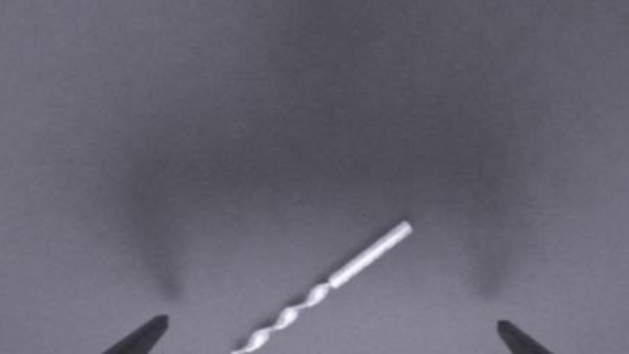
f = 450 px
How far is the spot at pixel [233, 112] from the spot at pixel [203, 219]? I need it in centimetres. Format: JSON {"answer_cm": 3.8}
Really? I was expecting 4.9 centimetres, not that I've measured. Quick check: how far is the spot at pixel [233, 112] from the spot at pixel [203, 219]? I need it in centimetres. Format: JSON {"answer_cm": 3.8}
